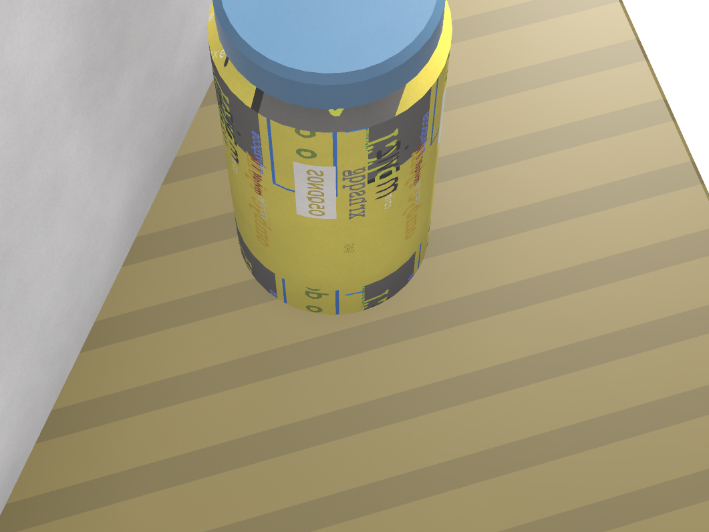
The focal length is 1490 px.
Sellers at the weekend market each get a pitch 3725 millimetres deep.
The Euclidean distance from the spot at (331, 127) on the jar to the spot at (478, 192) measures 138 millimetres.
